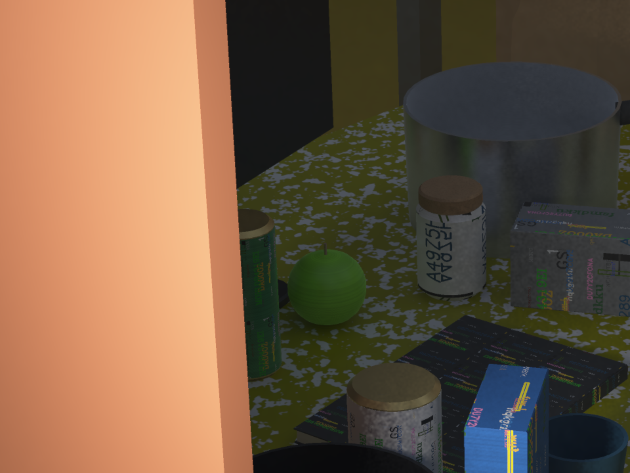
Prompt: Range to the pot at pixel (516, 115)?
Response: 2.17 m.

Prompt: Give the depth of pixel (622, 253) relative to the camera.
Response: 1.88 m.

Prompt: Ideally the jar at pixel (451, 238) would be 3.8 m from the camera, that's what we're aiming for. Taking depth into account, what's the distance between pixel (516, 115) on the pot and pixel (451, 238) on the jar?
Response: 0.29 m.

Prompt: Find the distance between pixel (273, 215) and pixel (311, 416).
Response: 0.41 m.

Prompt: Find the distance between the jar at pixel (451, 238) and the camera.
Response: 1.92 m.

